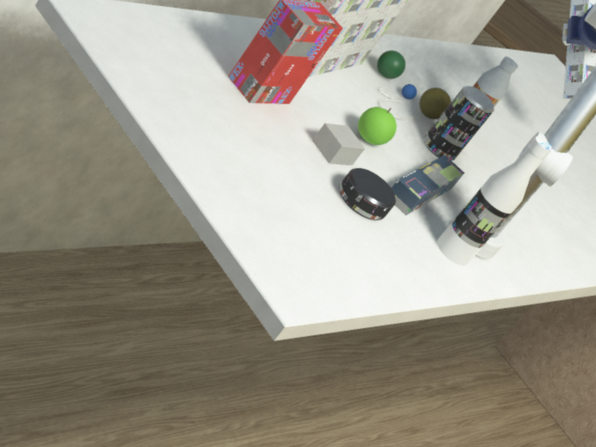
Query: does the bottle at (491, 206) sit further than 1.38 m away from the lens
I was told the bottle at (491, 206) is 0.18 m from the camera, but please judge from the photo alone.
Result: Yep.
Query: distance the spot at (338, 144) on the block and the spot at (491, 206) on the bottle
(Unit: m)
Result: 0.25 m.
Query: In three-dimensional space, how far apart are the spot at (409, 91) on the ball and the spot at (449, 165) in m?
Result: 0.24 m.
